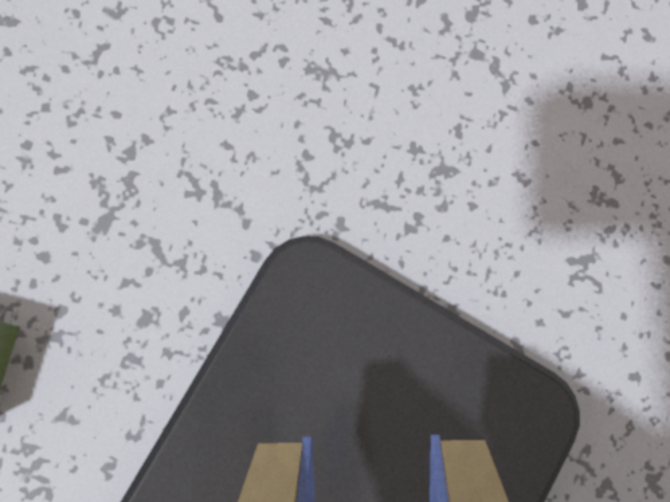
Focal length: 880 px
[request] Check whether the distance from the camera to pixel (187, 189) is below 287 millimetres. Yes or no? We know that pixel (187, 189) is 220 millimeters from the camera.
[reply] Yes
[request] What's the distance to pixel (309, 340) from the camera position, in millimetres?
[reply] 209
